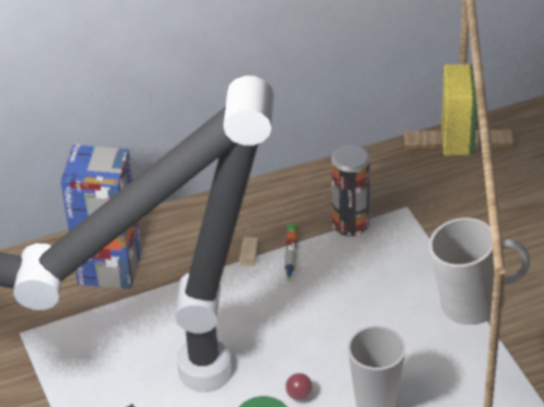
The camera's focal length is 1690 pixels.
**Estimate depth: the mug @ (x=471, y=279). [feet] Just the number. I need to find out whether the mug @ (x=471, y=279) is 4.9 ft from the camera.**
6.4

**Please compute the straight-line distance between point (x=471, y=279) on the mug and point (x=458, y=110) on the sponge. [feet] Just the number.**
1

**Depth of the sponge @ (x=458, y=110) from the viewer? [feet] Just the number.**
7.2

